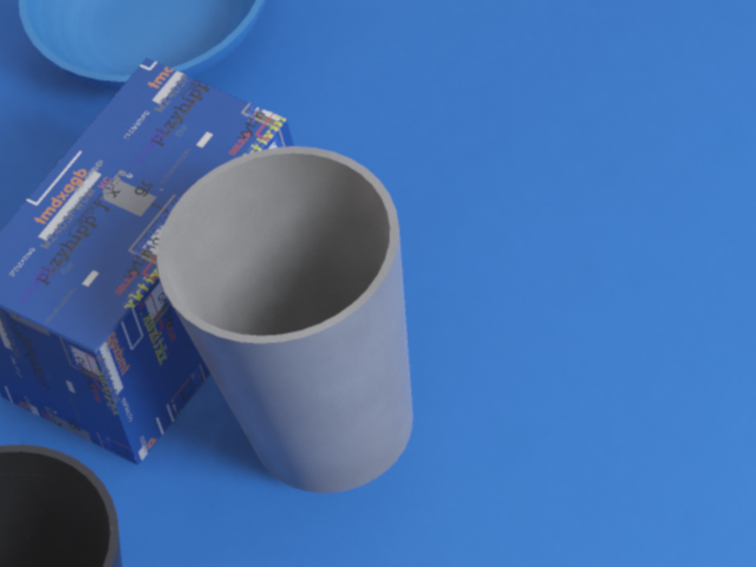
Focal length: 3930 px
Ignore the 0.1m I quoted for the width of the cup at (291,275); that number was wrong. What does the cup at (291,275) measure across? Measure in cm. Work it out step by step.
Distance ≈ 136.6 cm
Edge pixels: (186, 329), (404, 312)
Span in the image = √((404 − 186)² + (329 − 312)²) = 219 px
True span = distance × span in the image / focal length = 136.6 × 219 / 3930 = 7.6 cm
